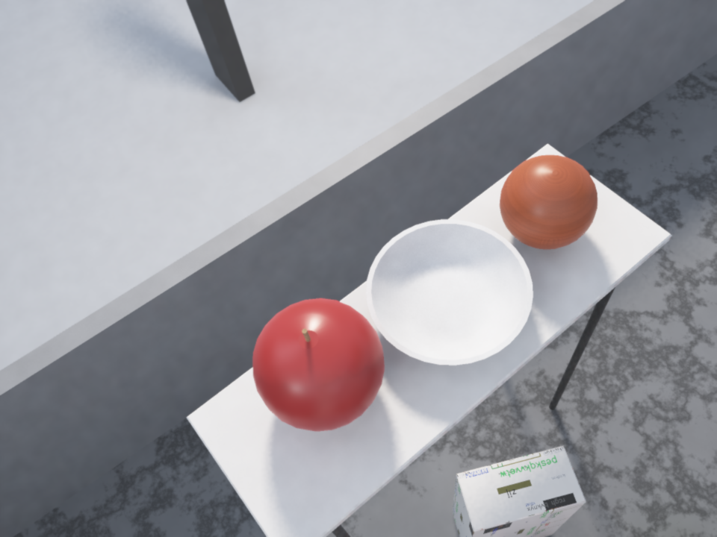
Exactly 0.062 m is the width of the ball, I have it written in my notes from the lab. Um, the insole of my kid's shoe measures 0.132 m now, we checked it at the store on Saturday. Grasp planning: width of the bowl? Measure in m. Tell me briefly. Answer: 0.108 m
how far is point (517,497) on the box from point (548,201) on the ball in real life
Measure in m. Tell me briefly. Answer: It comes to 0.261 m.
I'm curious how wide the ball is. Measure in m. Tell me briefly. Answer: No need to estimate: it's 0.062 m.
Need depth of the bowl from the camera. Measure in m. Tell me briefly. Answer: The camera is 0.45 m from the bowl.
